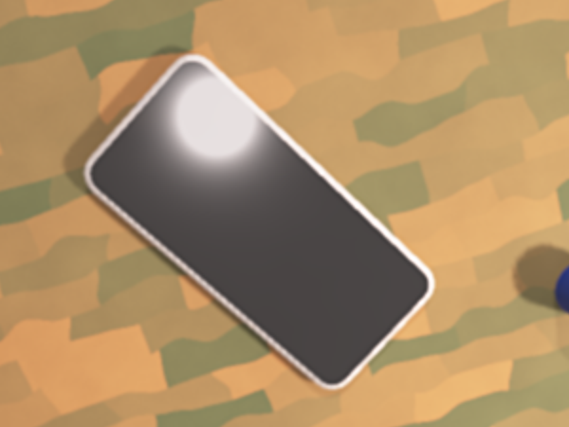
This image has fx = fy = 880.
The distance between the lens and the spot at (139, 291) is 366 millimeters.
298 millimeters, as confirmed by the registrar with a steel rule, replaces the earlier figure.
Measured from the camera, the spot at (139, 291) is 298 millimeters away.
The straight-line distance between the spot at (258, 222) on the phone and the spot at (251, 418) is 72 millimeters.
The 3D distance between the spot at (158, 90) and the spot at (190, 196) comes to 34 millimeters.
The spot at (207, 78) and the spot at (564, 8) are 120 millimeters apart.
